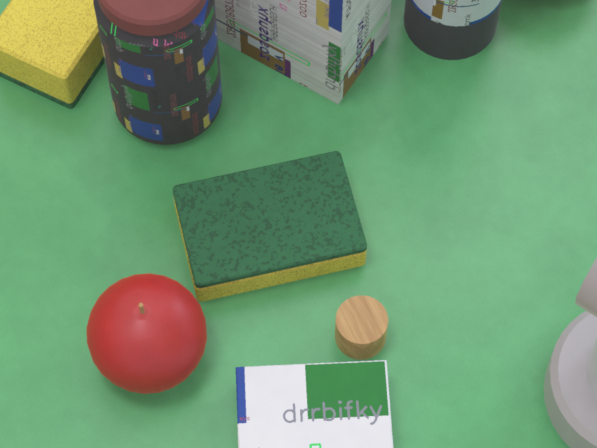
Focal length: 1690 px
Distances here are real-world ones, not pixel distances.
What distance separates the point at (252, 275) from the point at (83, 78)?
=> A string stretched from the point at (252, 275) to the point at (83, 78) would measure 17.4 centimeters.
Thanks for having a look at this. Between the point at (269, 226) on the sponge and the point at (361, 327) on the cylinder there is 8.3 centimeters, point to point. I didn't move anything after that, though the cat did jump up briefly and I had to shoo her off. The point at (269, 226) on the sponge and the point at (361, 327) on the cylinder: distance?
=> As the crow flies, the point at (269, 226) on the sponge to the point at (361, 327) on the cylinder is 8.3 centimeters.
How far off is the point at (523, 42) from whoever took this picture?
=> The camera sees the point at (523, 42) at a depth of 108.2 centimeters.
